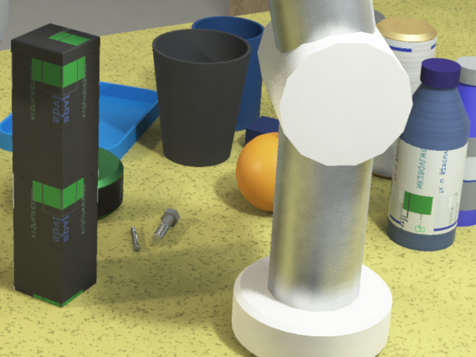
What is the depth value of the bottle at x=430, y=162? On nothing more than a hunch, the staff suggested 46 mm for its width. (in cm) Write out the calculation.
Actual size ≈ 5.3 cm
Edge pixels: (395, 150), (465, 159)
Apparent size = √((465 − 395)² + (159 − 150)²) = 71 px
Focal length ≈ 1340 px
Depth = focal length × actual size / apparent size = 1340 × 5.3 / 71 = 100.0 cm
